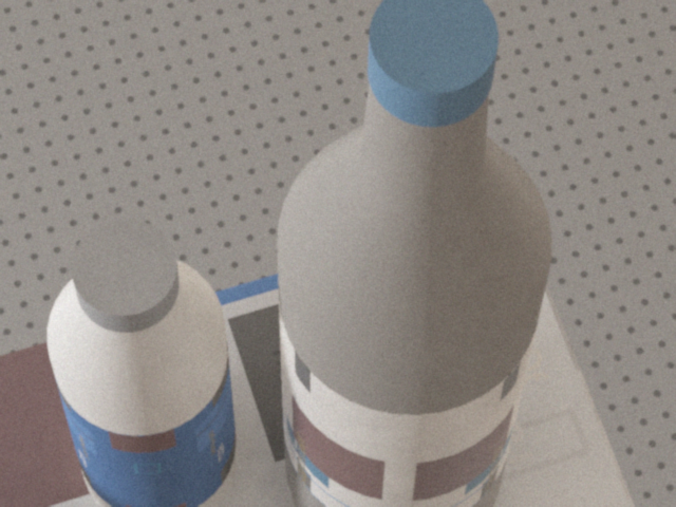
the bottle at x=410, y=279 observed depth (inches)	24
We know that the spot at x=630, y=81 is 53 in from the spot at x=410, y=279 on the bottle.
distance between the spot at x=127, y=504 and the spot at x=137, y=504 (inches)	0.2
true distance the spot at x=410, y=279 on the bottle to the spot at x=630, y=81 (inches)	53
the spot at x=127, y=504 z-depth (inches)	30.8
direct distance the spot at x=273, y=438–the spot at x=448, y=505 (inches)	3.6
